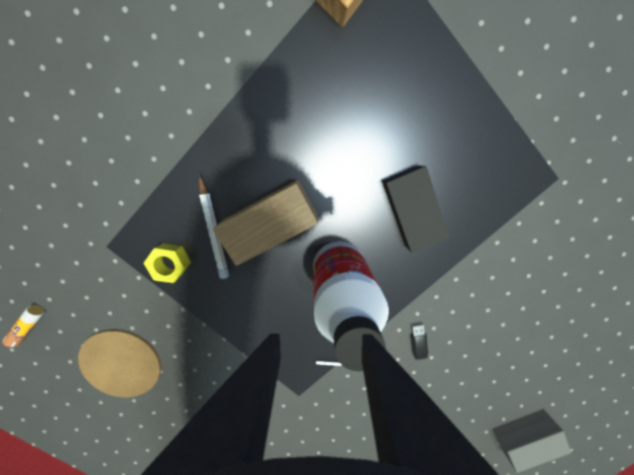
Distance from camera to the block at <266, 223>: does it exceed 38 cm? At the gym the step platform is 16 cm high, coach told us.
nope
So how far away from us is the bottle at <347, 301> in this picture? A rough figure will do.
19 cm
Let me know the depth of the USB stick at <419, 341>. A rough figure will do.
31 cm
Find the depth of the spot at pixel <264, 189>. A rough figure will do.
27 cm
